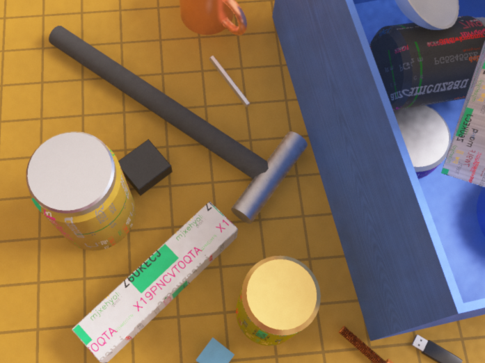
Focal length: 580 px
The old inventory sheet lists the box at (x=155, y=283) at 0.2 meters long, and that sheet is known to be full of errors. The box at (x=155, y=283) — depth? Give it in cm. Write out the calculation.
Actual size ≈ 18.2 cm
Endpoints: (88, 347), (226, 218)
Size in pixels = √((226 - 88)² + (347 - 218)²) = 189 px
Depth = focal length · actual size / size in pixels = 580 · 18.2 / 189 = 55.9 cm
